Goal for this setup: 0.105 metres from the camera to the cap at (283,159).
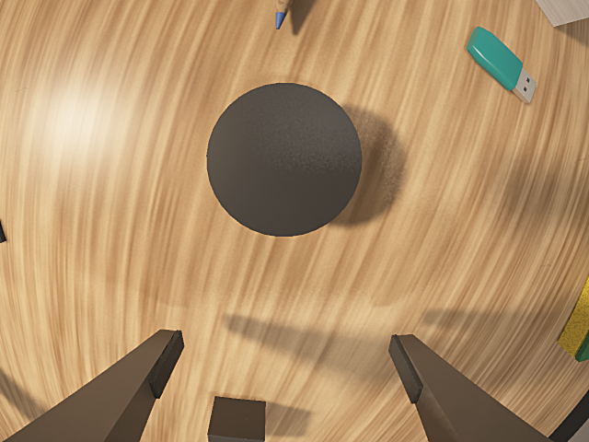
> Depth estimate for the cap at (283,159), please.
The camera is 0.08 metres from the cap at (283,159).
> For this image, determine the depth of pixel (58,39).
About 0.082 metres from the camera.
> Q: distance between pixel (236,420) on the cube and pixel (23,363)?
My estimate is 0.161 metres.
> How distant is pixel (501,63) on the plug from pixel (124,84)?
They're about 0.15 metres apart.
